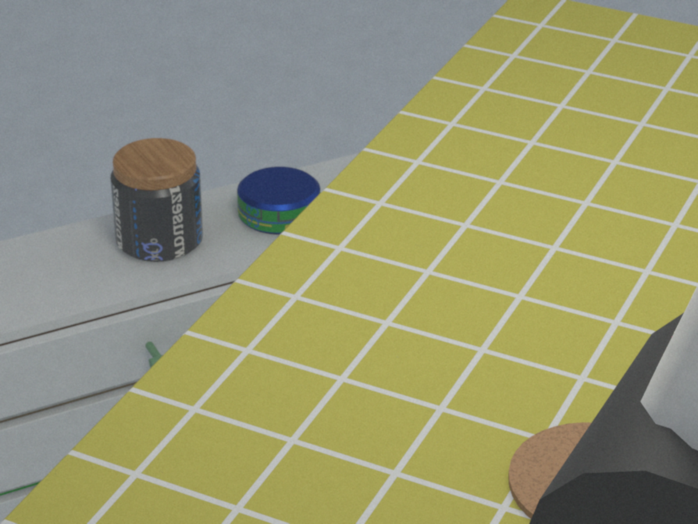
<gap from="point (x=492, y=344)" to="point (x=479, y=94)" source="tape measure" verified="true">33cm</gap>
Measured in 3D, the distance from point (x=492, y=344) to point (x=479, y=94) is 33cm.
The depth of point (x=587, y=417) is 98cm.
